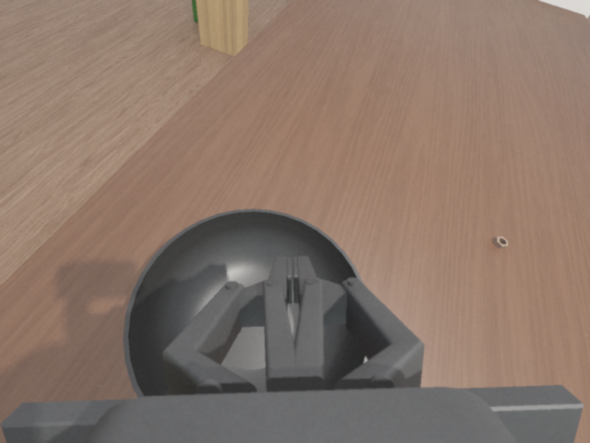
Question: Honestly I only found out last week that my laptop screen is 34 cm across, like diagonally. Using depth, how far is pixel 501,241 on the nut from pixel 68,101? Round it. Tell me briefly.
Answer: The 3D distance between pixel 501,241 on the nut and pixel 68,101 comes to 162 cm.

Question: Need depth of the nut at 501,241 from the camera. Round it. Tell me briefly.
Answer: Relative to the camera, the nut at 501,241 sits at a depth of 36 cm.

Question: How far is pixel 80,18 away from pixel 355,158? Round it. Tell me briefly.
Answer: The Euclidean distance from pixel 80,18 to pixel 355,158 measures 204 cm.

